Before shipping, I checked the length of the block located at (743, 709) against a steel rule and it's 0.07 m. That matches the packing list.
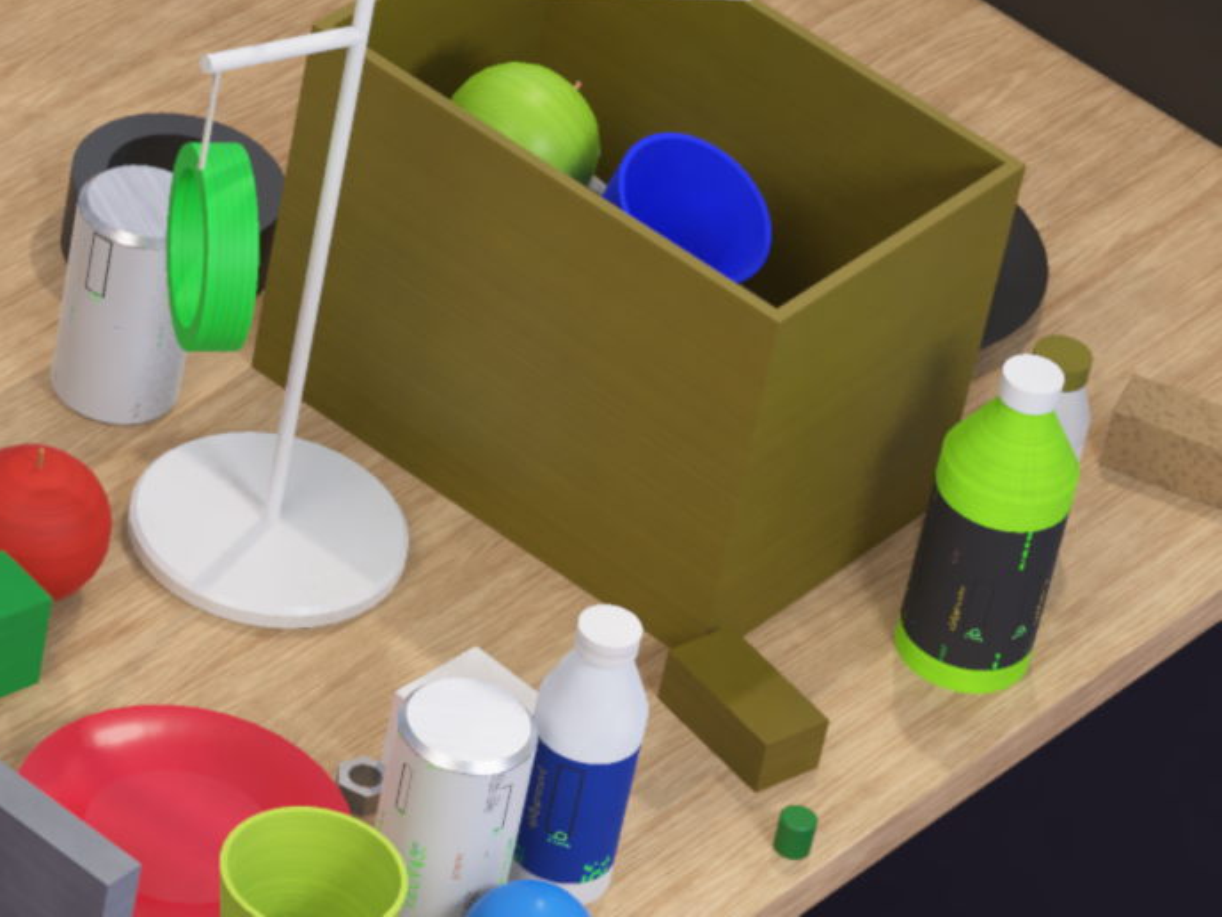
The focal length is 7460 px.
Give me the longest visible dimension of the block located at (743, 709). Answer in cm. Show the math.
True span ≈ 7.0 cm (given)
There's nothing to calculate: the length is 7.0 cm.
